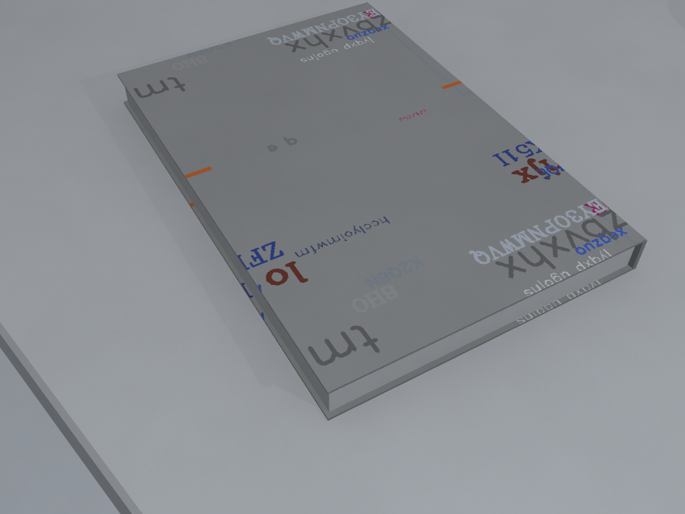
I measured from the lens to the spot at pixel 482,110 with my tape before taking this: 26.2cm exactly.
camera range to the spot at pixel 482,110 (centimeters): 26.2
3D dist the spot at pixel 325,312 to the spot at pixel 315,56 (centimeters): 12
